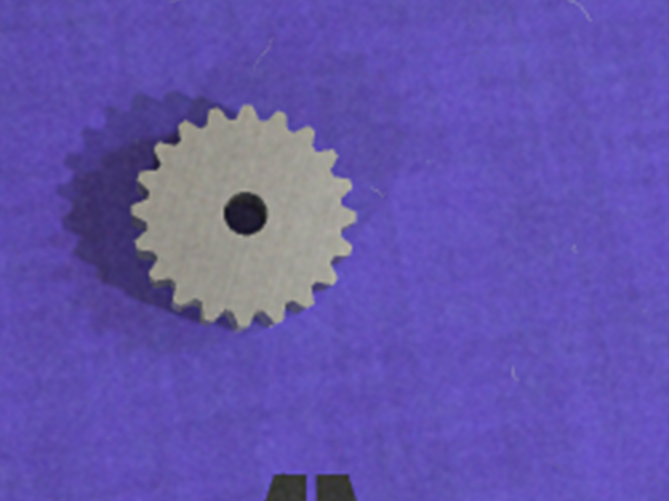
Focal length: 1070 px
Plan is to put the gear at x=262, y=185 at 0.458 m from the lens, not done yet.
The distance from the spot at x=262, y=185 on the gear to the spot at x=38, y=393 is 0.068 m.
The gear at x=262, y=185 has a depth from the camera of 0.238 m.
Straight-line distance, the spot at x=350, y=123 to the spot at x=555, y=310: 0.067 m.
